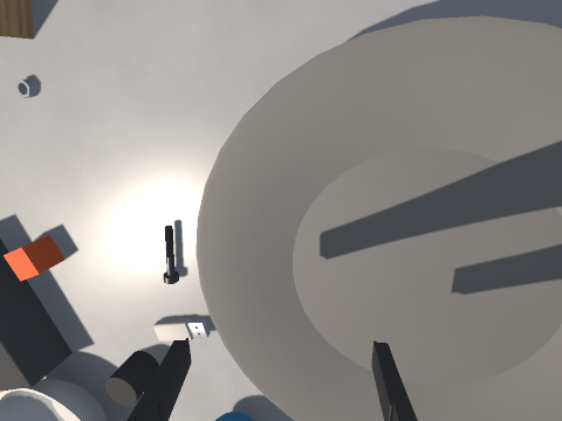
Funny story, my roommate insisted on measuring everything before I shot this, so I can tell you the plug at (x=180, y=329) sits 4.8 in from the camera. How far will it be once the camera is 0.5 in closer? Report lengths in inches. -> 4.3 in
